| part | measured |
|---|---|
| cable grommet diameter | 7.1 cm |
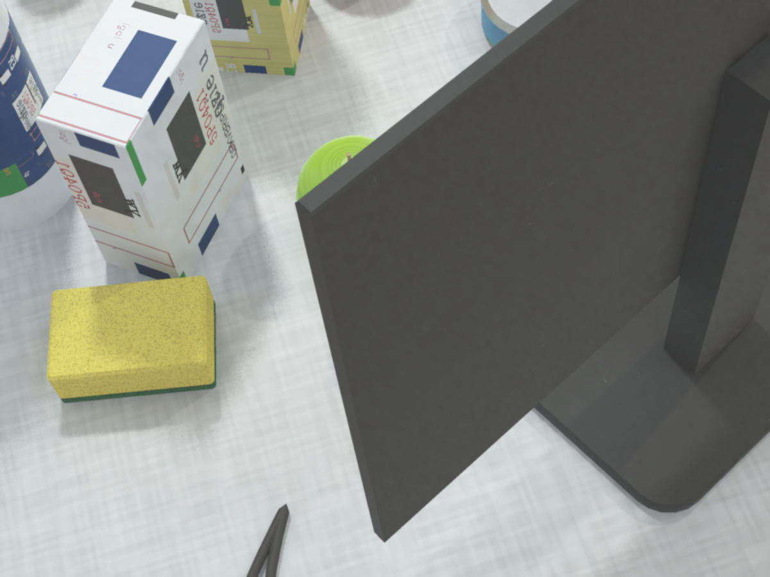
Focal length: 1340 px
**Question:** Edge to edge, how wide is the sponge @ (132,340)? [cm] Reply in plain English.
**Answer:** The sponge @ (132,340) has a width of 7.1 cm.

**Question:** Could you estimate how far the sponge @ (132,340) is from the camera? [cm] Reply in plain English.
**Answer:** Relative to the camera, the sponge @ (132,340) sits at a depth of 83 cm.

